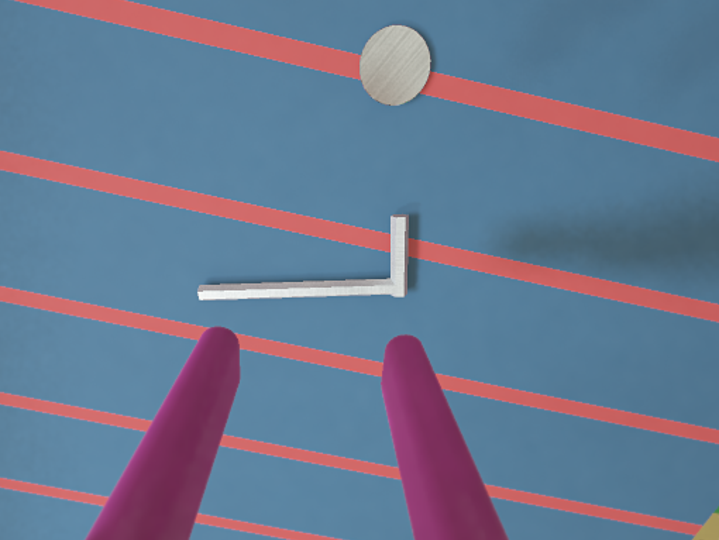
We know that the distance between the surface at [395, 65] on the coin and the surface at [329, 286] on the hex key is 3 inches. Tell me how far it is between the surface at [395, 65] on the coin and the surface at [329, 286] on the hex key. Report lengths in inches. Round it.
3 inches
